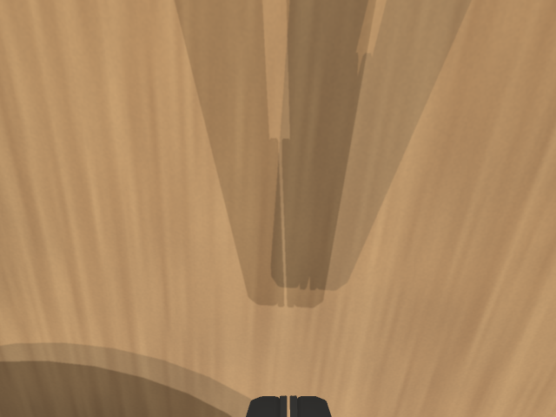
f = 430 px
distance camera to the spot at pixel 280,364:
4 in
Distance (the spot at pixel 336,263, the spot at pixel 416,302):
1 in
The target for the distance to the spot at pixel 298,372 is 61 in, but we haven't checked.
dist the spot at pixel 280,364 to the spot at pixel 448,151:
3 in
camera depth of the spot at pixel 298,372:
4 in
